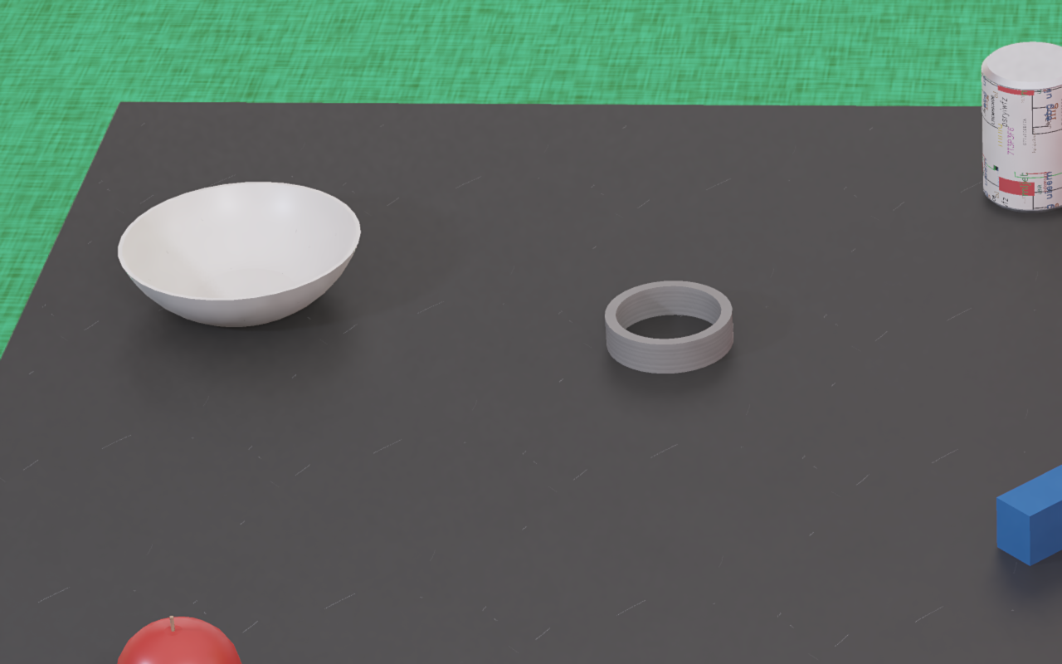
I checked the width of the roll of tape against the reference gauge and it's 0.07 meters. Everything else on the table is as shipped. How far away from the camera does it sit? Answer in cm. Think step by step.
Real span = 7.0 cm (your figure)
Endpoints: (606, 330), (732, 324)
Span in the image = sqrt((732 - 606)^2 + (330 - 324)^2) = 126 px
Focal length: about 4420 px
Depth = focal length * real span / span in the image = 4420 * 7.0 / 126 = 245.6 cm
